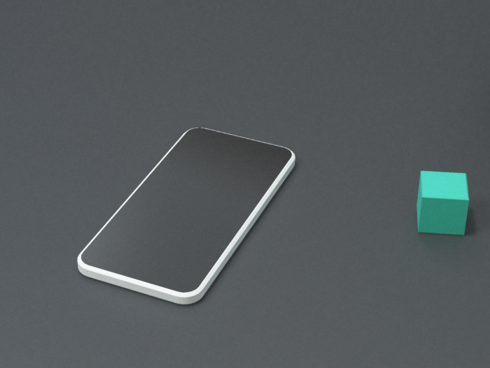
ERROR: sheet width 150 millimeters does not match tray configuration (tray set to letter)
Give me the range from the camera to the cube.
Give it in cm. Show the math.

Physical size ≈ 2.9 cm
Endpoints: (417, 201), (468, 204)
Size in pixels = √((468 - 417)² + (204 - 201)²) = 51 px
Focal length ≈ 1210 px
Distance from the camera = focal length × physical size / size in pixels = 1210 × 2.9 / 51 = 68.8 cm
